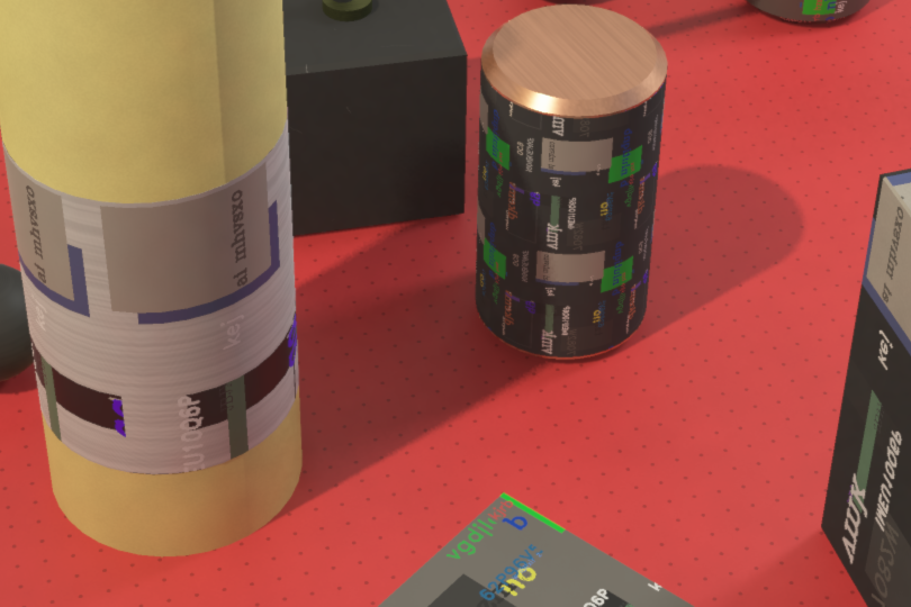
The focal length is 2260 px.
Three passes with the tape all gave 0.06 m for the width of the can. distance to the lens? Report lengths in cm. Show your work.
True size ≈ 6.0 cm (given)
Edges: (479, 179), (656, 184)
Size in pixels = sqrt((656 - 479)^2 + (184 - 179)^2) = 177 px
Depth = focal length * true size / size in pixels = 2260 * 6.0 / 177 = 76.6 cm
